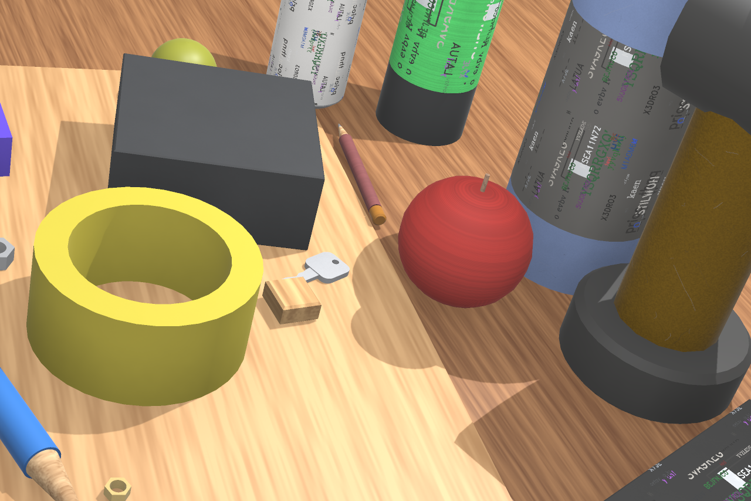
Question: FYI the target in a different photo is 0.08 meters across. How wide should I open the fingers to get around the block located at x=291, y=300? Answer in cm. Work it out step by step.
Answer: Distance: about 66.1 cm
Edge pixels: (267, 303), (316, 296)
Size in pixels = sqrt((316 - 267)^2 + (303 - 296)^2) = 49 px
Focal length: about 1290 px
Real size = distance * size in pixels / focal length = 66.1 * 49 / 1290 = 2.5 cm
